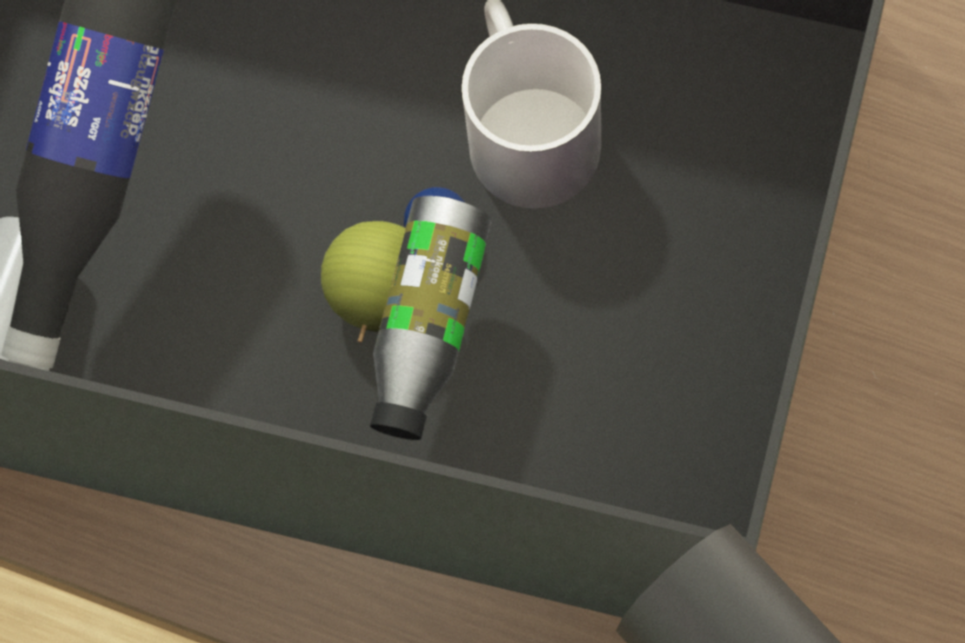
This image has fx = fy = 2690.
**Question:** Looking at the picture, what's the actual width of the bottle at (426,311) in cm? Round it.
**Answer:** 5 cm

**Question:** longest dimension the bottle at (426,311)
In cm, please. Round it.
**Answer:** 14 cm

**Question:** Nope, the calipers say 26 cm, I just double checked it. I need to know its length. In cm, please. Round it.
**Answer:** 26 cm

